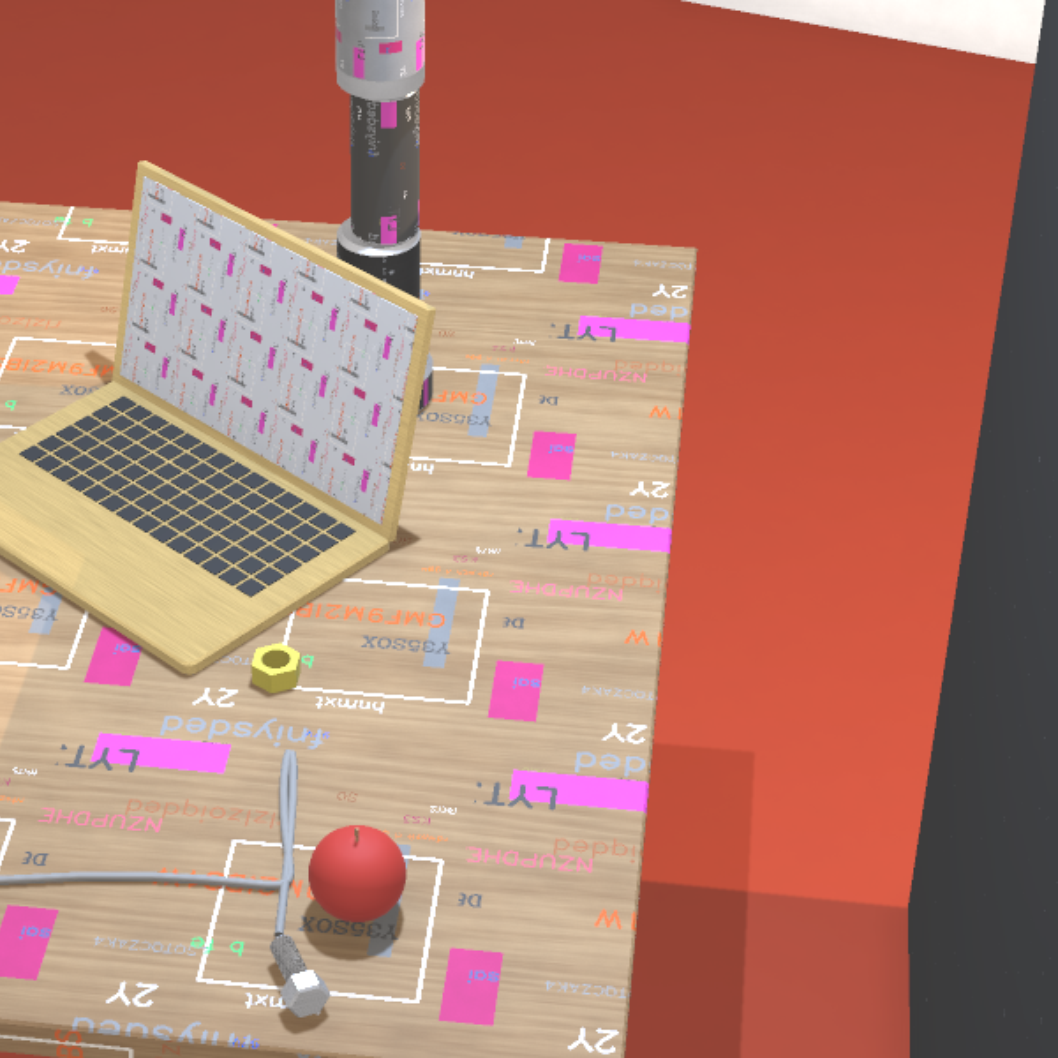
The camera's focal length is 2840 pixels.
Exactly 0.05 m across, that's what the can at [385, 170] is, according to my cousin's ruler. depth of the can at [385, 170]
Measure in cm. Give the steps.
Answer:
Physical size = 5.0 cm (your figure)
Edge pixels: (351, 167), (418, 167)
Apparent size = 418 - 351 = 67 px
Distance = focal length * physical size / apparent size = 2840 * 5.0 / 67 = 211.9 cm
